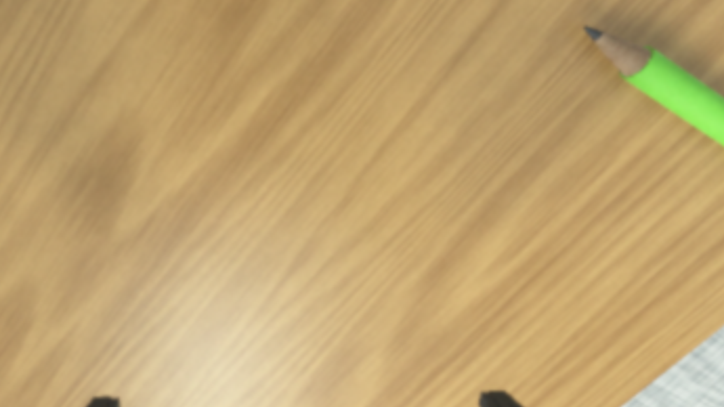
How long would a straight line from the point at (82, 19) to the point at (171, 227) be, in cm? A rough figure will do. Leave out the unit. 5
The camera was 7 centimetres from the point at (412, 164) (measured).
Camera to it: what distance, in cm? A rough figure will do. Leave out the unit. 7
